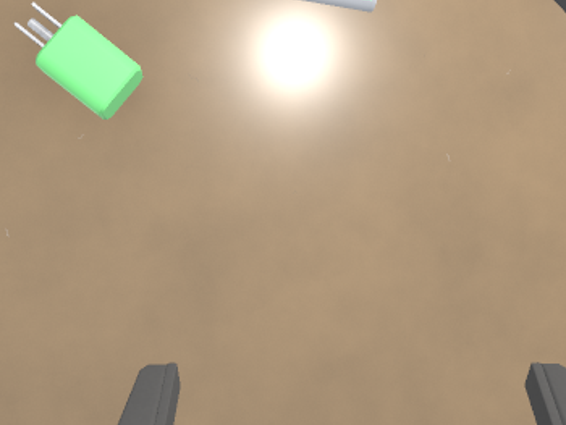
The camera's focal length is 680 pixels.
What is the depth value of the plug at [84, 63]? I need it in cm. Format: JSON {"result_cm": 33.1}
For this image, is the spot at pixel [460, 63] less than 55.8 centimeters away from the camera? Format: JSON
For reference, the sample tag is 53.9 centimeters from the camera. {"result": true}
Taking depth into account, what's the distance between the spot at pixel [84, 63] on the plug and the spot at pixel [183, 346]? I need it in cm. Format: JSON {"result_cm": 15.1}
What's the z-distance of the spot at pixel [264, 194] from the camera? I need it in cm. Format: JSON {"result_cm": 36.9}
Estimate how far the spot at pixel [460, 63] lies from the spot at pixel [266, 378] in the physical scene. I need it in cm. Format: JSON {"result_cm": 20.7}
